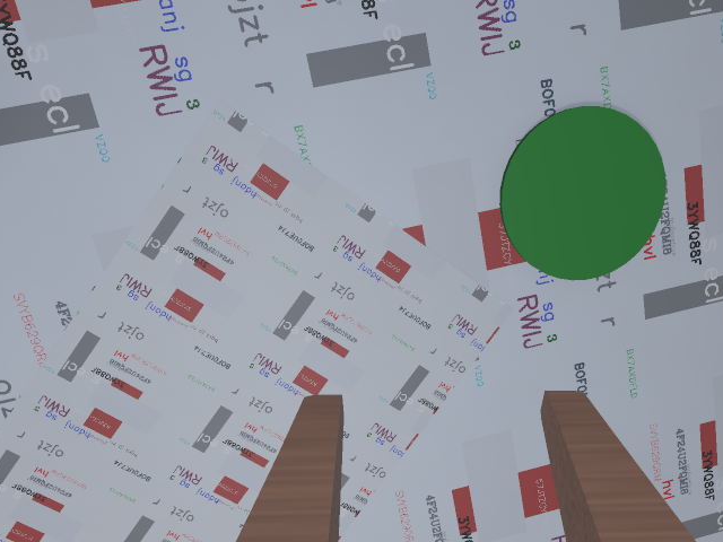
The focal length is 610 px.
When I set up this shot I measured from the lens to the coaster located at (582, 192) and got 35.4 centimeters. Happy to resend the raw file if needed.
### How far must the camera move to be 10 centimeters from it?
25.4 centimeters

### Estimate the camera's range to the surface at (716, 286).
38.2 centimeters

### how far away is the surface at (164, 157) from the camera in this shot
33.1 centimeters

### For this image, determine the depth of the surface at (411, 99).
33.6 centimeters

